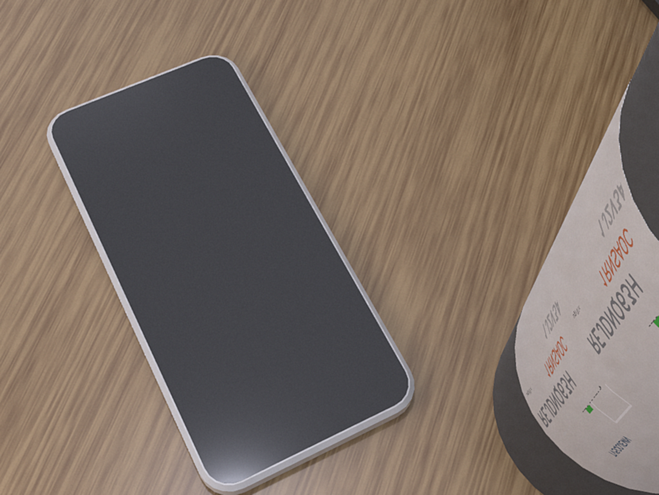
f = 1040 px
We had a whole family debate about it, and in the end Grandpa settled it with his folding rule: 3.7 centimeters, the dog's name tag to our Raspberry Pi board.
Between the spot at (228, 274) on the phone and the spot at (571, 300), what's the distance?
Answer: About 13.7 centimeters.
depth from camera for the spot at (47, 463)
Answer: Close to 32.2 centimeters.
